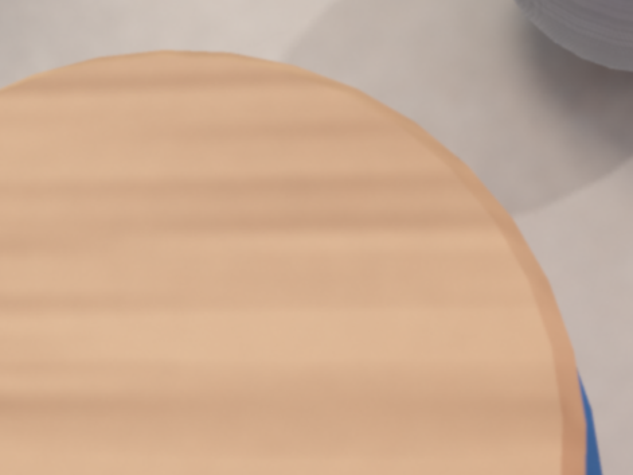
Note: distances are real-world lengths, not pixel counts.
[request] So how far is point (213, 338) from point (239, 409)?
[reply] 7 mm
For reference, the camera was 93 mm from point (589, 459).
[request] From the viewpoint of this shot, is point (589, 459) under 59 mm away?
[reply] no
